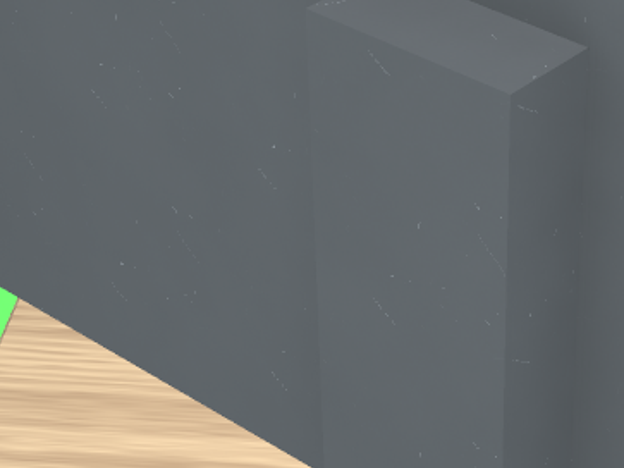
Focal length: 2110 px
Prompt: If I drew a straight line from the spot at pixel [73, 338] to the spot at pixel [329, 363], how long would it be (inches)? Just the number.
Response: 13.6

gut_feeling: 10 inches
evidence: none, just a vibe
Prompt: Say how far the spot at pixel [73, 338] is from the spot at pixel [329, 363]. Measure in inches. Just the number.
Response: 13.6

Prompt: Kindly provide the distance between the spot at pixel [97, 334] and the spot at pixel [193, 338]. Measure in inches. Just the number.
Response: 1.8

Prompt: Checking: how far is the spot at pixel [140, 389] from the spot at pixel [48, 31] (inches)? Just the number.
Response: 10.1

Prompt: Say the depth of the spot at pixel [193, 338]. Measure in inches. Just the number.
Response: 22.7

